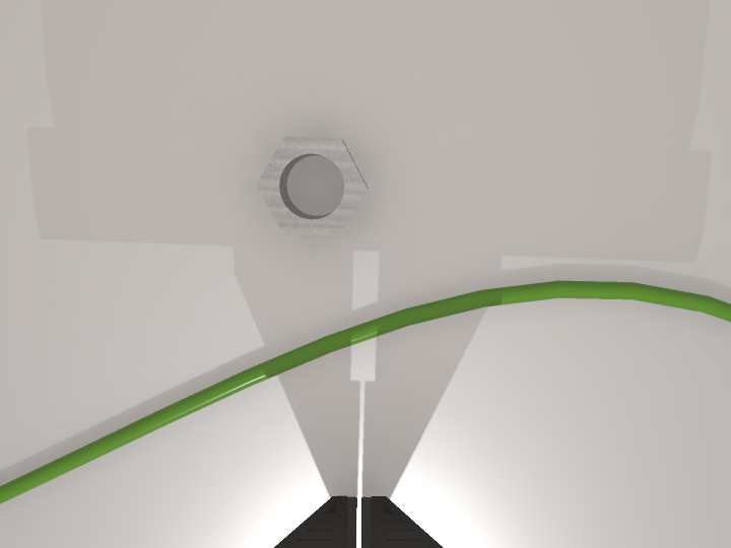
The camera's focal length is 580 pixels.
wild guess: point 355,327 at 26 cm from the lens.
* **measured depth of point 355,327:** 13 cm.
